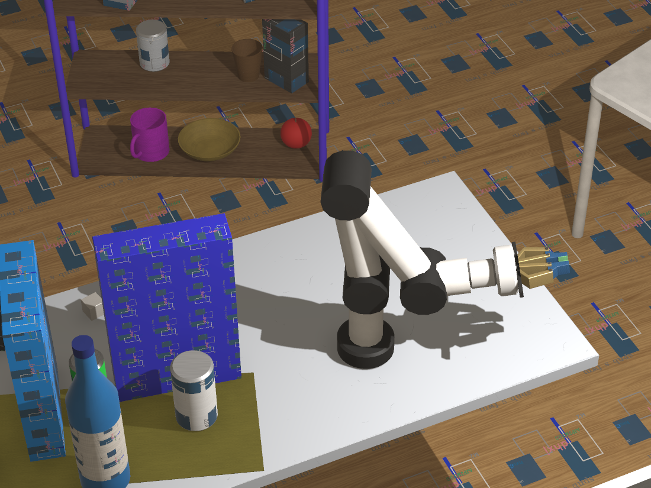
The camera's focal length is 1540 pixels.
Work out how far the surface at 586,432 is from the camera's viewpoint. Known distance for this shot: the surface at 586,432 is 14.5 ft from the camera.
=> The surface at 586,432 has a depth from the camera of 14.5 ft.
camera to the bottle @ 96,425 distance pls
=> The distance from the camera to the bottle @ 96,425 is 9.7 ft.
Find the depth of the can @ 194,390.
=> The distance from the camera to the can @ 194,390 is 10.3 ft.
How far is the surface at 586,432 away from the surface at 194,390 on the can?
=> The Euclidean distance from the surface at 194,390 on the can to the surface at 586,432 measures 5.4 ft.
